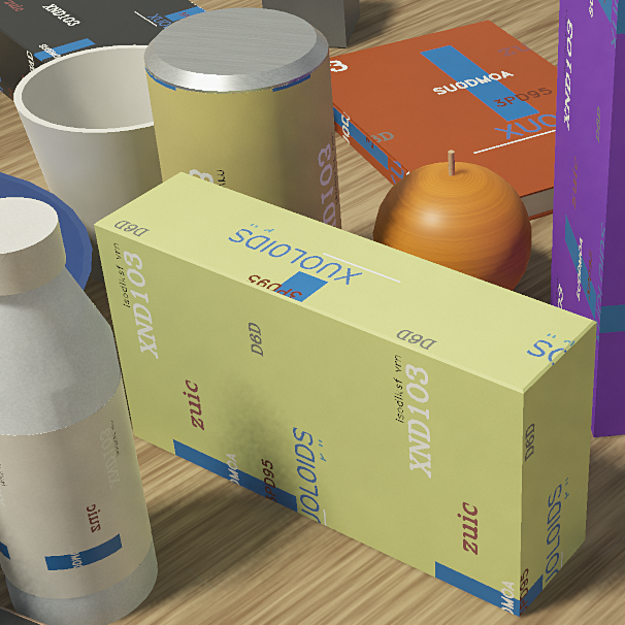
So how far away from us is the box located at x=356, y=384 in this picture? About 44.6 cm from the camera.
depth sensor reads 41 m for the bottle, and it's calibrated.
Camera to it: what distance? It looks closer to 40.6 cm, so I'd double-check that 41 m.
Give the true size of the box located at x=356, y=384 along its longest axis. It's 17.4 cm long.
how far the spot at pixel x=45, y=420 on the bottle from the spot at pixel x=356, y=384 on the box approx 9.2 cm
